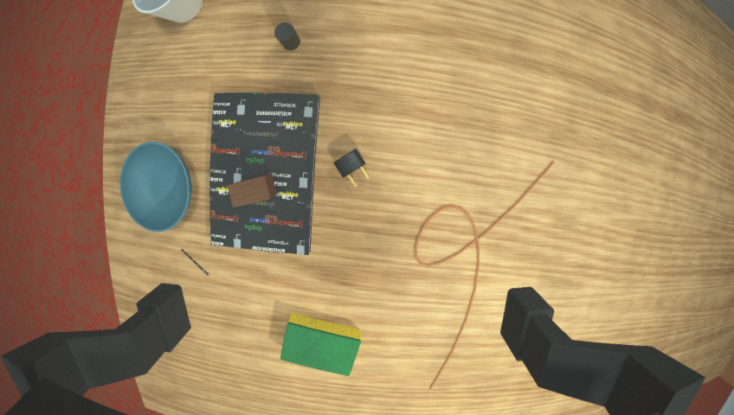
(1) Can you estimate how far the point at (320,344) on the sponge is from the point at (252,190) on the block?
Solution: 23.6 cm
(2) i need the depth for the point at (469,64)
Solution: 40.2 cm
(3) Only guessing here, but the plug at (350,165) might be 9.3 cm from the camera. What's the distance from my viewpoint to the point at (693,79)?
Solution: 39.9 cm
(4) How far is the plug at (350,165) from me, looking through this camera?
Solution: 40.5 cm
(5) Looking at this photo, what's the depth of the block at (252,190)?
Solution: 37.9 cm
